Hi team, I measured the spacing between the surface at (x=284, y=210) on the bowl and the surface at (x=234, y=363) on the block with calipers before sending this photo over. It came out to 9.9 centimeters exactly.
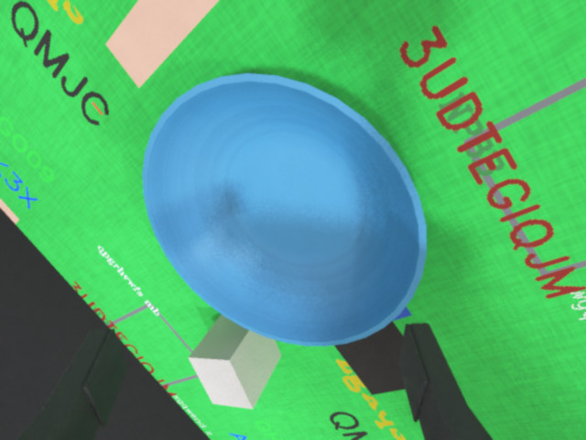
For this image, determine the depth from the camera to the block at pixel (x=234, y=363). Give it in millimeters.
250 mm
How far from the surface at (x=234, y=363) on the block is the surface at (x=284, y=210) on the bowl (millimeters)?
99 mm
